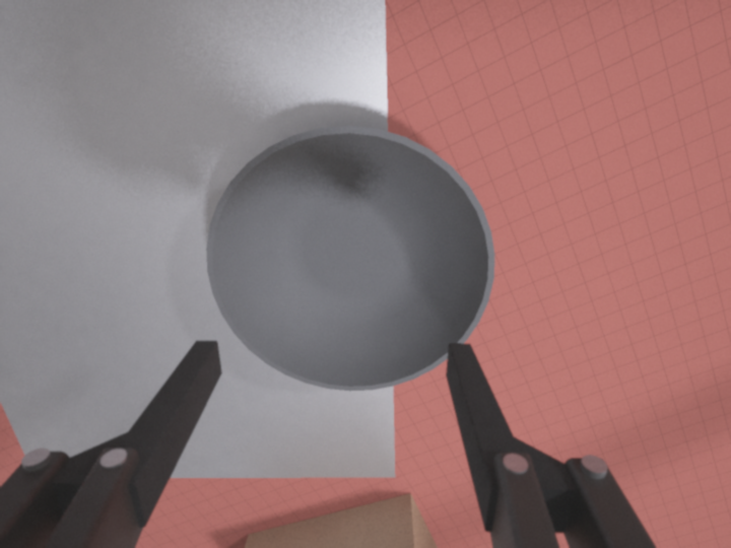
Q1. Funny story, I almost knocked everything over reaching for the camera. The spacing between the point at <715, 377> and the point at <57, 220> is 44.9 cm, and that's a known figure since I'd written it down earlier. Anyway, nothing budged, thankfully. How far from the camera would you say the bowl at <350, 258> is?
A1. approx. 28.9 cm

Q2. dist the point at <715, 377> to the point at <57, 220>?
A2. 44.9 cm

